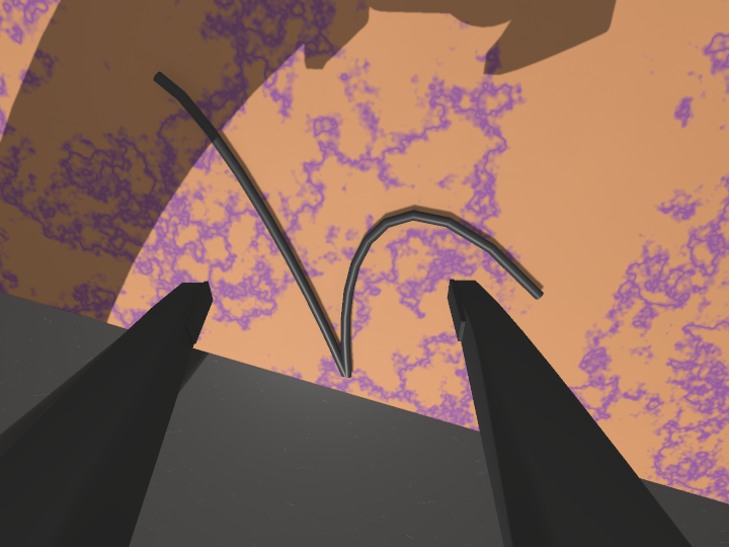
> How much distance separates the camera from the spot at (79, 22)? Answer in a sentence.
The spot at (79, 22) has a depth from the camera of 23.8 cm.
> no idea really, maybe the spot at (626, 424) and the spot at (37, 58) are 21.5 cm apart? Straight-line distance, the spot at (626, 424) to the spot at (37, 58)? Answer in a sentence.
The vector from the spot at (626, 424) to the spot at (37, 58) has a length of 41.3 cm.
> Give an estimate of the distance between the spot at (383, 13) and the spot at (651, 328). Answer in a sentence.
In the real scene, the spot at (383, 13) and the spot at (651, 328) are separated by 23.9 cm, point to point.
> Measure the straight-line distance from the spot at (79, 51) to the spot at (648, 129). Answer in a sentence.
Measured in 3D, the distance from the spot at (79, 51) to the spot at (648, 129) is 30.6 cm.
